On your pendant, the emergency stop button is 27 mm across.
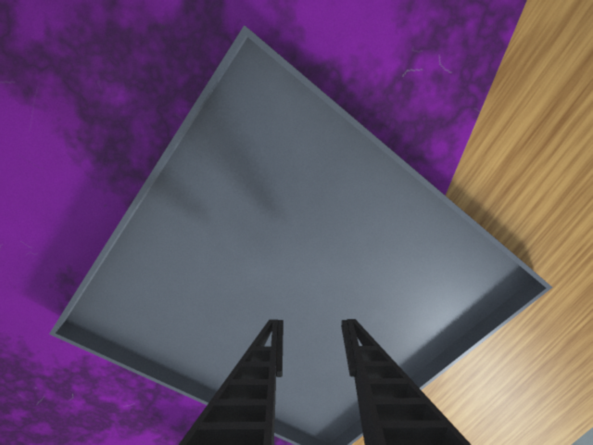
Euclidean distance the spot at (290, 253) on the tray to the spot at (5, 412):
205 mm.
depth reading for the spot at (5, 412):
215 mm.
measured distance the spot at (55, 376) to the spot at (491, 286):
248 mm.
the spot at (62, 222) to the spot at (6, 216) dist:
24 mm.
